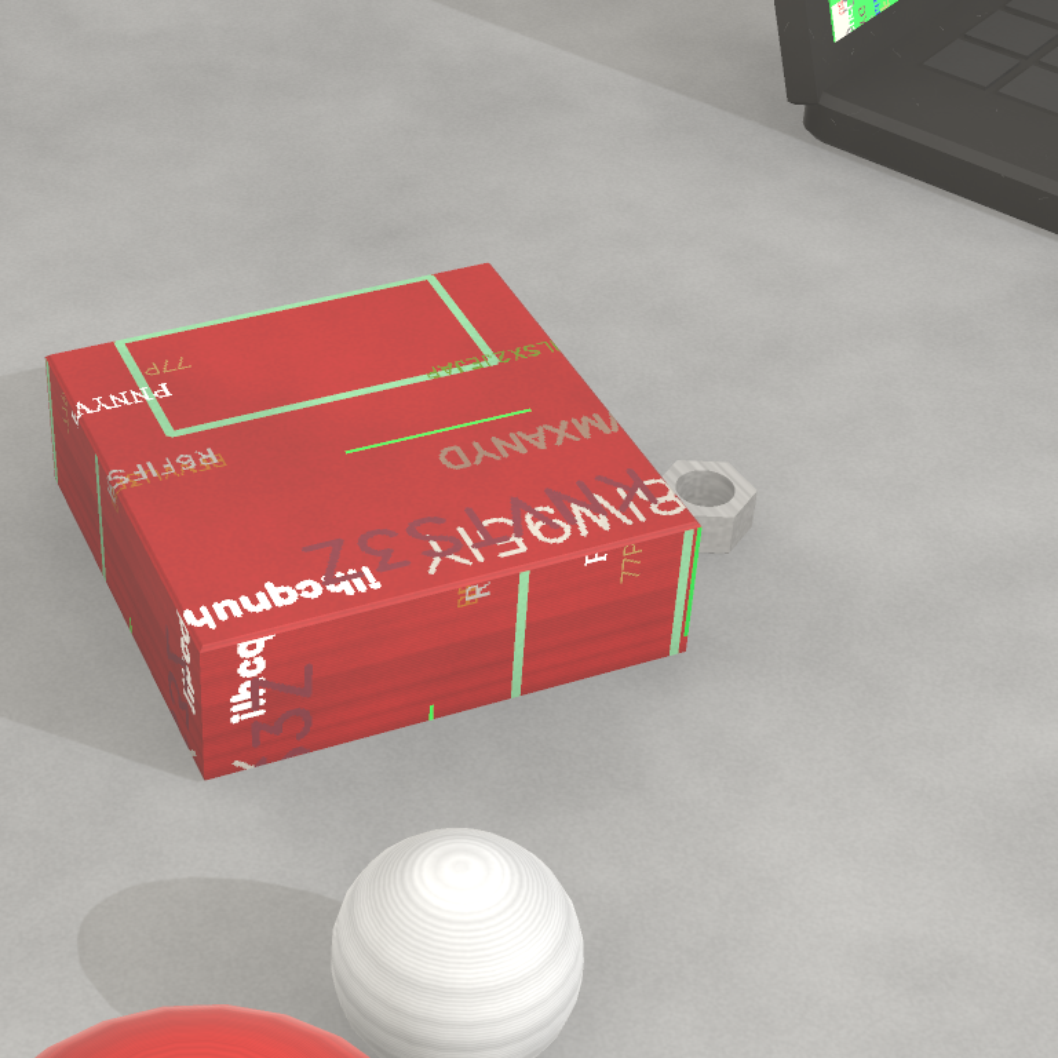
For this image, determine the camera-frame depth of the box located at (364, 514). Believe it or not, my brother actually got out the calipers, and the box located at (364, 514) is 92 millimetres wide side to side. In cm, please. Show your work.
Actual size = 9.2 cm, as given
Edge pixels: (103, 574), (626, 433)
Size in pixels = sqrt((626 - 103)^2 + (574 - 433)^2) = 542 px
Focal length: about 2460 px
Depth = focal length * actual size / size in pixels = 2460 * 9.2 / 542 = 41.8 cm
